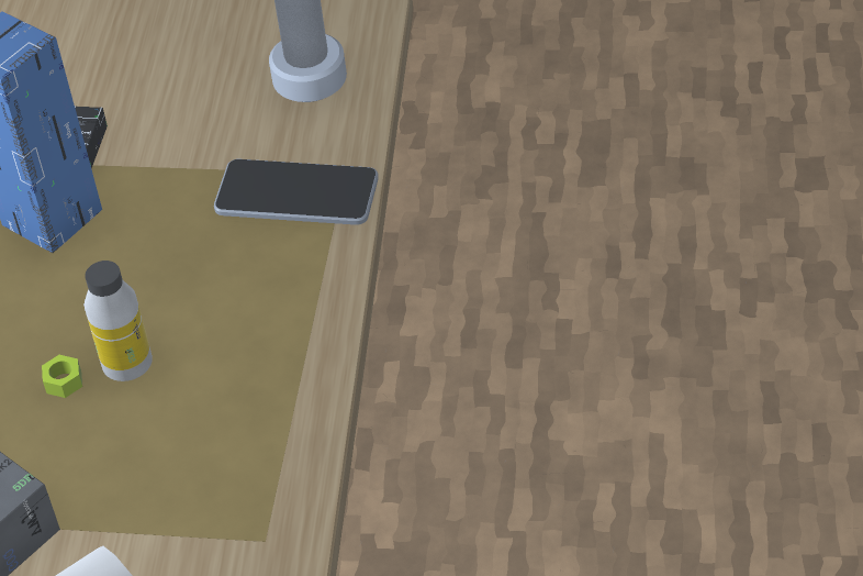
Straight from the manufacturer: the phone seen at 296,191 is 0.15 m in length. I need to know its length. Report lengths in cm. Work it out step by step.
Physical size ≈ 15.0 cm (from the question)
There's nothing to calculate: the length is 15.0 cm.
